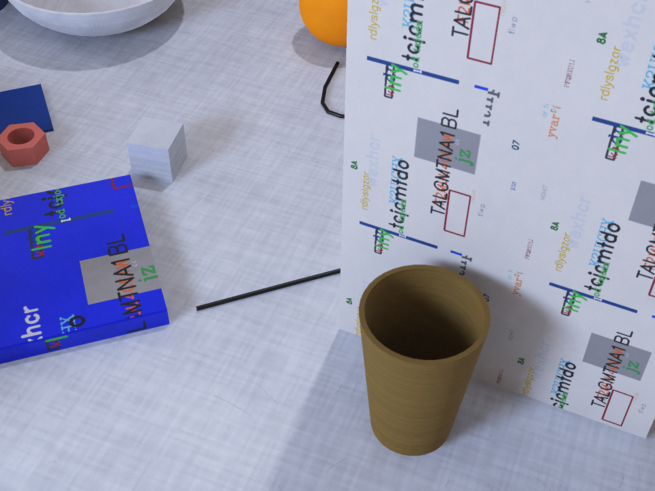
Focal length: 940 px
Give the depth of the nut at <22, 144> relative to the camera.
28.7 inches.
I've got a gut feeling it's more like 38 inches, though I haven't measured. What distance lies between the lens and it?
28.7 inches.
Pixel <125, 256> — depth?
25.5 inches.
